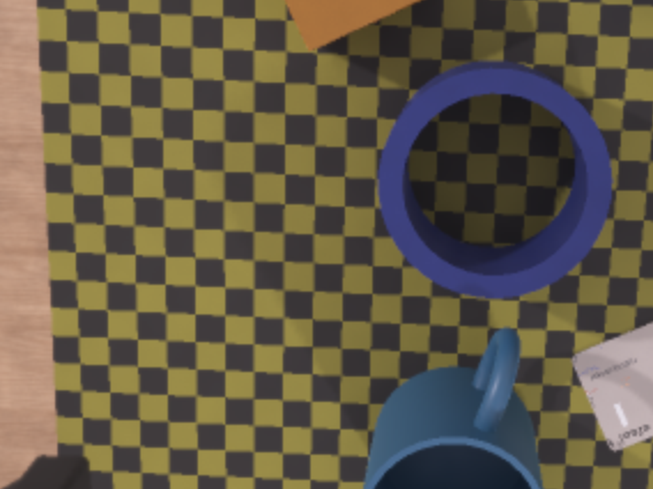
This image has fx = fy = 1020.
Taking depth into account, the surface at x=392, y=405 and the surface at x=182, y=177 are 14cm apart.
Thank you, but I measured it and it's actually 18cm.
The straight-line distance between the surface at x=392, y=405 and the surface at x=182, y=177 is 18cm.
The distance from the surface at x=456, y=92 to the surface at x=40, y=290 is 142cm.
